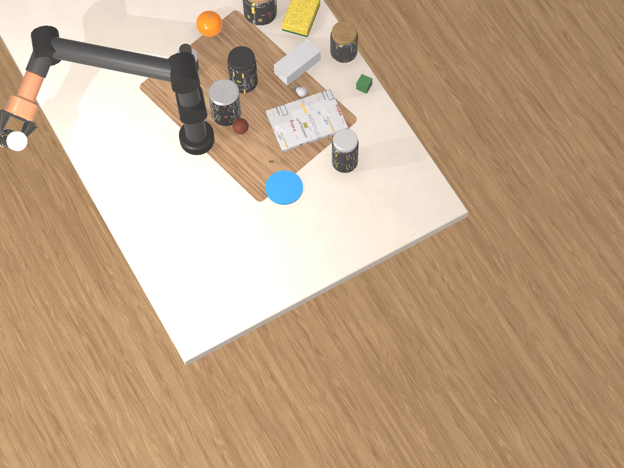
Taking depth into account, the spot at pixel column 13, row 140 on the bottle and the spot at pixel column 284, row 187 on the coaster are 2 ft apart.
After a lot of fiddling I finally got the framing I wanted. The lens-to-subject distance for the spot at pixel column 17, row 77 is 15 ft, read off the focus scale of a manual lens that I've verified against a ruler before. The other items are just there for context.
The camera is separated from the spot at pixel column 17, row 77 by 15 ft.
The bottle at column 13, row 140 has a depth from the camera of 11 ft.
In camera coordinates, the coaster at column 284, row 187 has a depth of 11 ft.
